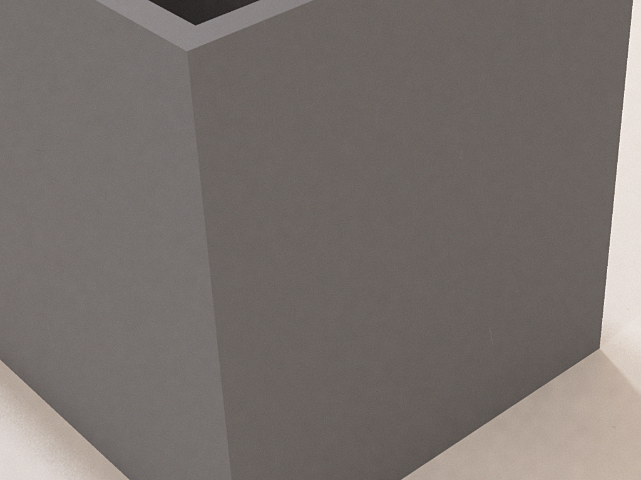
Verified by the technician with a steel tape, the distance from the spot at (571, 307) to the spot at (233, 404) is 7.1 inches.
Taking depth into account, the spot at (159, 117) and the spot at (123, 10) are 1.3 inches apart.
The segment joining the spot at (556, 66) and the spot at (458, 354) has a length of 4.6 inches.
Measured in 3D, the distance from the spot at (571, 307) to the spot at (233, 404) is 7.1 inches.
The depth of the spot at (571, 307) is 23.2 inches.
